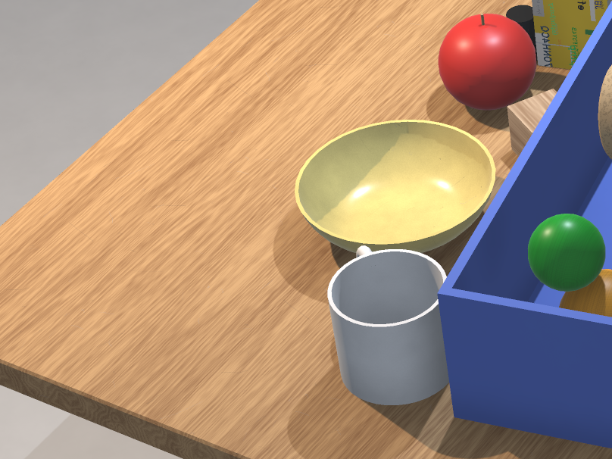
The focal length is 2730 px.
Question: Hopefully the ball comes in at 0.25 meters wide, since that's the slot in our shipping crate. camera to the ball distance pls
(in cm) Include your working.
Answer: Physical size: about 5.6 cm
Edges: (528, 252), (605, 252)
Size in the image = 605 - 528 = 77 px
Depth = focal length * physical size / size in the image = 2730 * 5.6 / 77 = 198.5 cm
